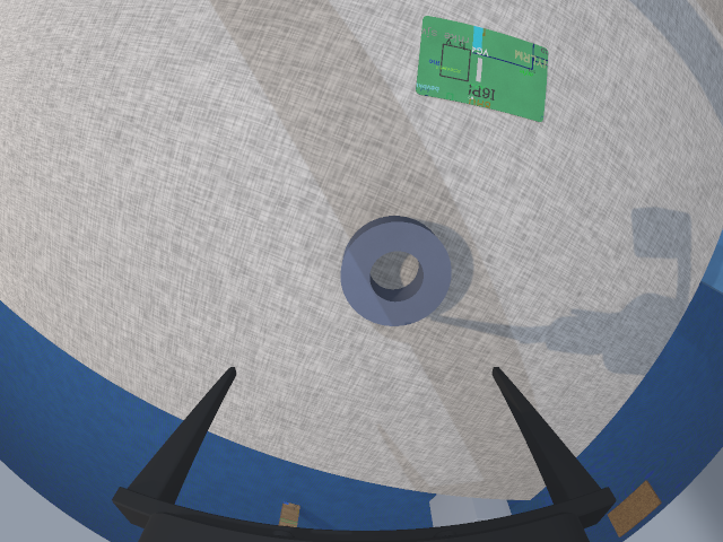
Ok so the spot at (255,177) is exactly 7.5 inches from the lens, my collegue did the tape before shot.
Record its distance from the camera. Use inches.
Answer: 7.5 inches
